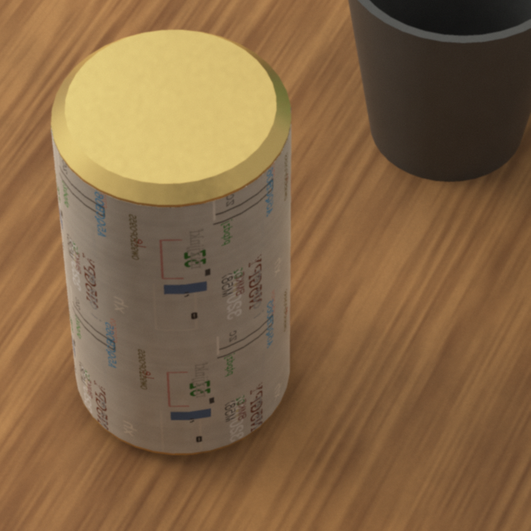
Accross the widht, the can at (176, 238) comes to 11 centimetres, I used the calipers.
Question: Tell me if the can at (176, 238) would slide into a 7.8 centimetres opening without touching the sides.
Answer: no

